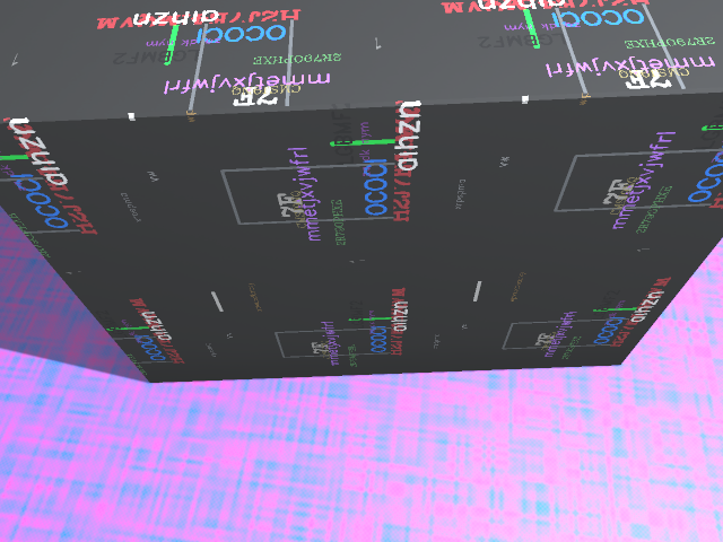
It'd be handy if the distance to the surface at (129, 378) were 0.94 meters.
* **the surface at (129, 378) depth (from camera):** 0.28 meters.
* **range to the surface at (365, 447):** 0.26 meters.
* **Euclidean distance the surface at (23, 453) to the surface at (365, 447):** 0.15 meters.
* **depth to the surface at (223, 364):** 0.26 meters.
